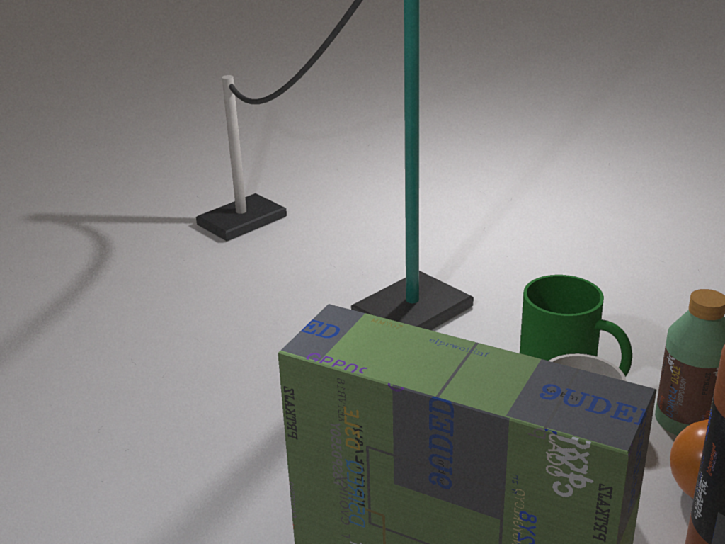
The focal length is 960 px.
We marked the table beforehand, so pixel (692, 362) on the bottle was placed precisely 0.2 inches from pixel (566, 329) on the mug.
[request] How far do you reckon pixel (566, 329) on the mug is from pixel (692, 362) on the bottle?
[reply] Roughly 4.3 inches. The 0.2 inches figure must have the wrong number or unit.
